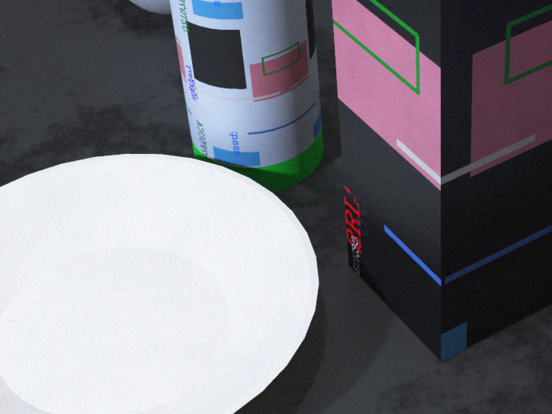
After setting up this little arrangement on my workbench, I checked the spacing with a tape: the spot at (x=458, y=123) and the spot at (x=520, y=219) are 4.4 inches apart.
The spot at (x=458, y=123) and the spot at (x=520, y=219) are 4.4 inches apart.
